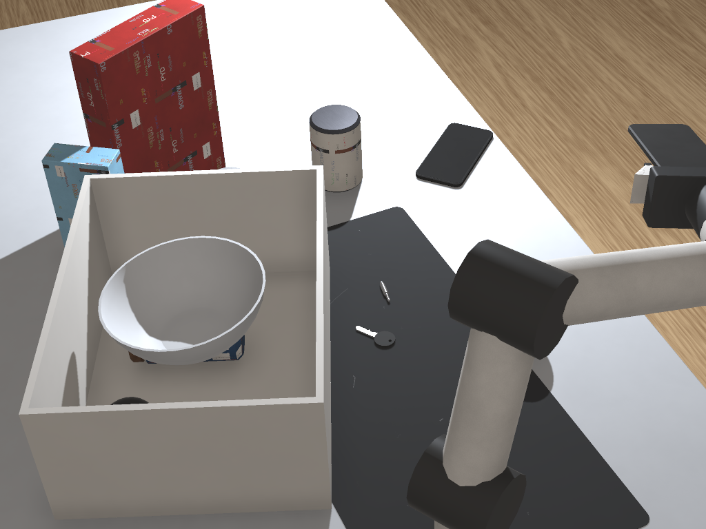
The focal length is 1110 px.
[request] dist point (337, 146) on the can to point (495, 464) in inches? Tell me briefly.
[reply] 28.6 inches
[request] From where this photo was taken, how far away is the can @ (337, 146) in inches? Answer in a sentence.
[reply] The can @ (337, 146) sits about 62.1 inches away.
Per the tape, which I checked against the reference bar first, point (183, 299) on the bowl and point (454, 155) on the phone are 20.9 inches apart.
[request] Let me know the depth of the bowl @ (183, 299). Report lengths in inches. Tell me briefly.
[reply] Depth: 53.3 inches.
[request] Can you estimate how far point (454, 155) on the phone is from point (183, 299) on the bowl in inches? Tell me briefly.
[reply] 20.9 inches, going by the figure you gave.
